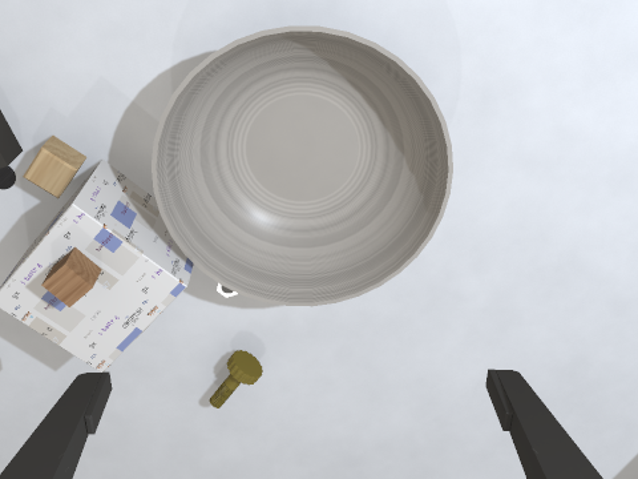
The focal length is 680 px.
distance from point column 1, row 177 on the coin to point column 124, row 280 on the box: 5 inches
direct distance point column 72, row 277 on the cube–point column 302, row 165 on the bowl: 7 inches
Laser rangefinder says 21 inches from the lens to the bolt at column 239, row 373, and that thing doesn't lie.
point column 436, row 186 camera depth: 17 inches
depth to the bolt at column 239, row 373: 21 inches
